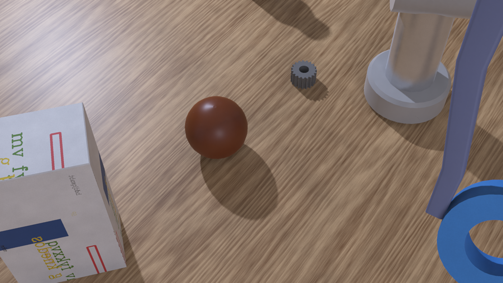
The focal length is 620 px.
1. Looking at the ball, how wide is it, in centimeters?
around 6.5 cm
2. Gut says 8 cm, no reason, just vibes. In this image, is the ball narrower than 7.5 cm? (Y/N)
Y
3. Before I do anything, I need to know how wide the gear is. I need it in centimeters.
around 3 cm
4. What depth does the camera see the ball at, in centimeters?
around 62.7 cm
